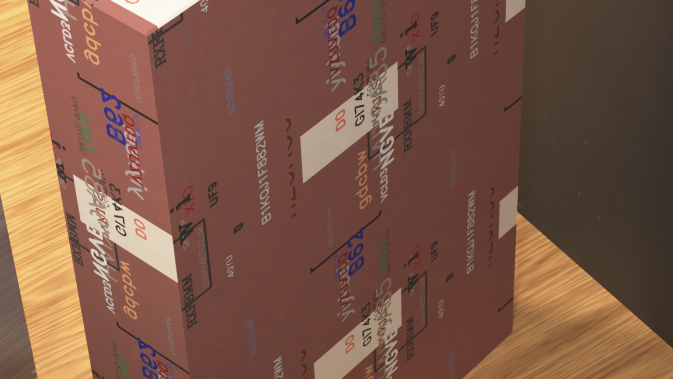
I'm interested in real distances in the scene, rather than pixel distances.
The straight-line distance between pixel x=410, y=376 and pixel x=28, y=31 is 340 mm.
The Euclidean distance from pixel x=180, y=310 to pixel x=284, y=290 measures 57 mm.
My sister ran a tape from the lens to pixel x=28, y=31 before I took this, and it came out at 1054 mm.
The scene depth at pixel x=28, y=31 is 1054 mm.
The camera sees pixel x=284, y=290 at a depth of 715 mm.
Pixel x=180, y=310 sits 669 mm from the camera.
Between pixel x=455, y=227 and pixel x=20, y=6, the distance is 366 mm.
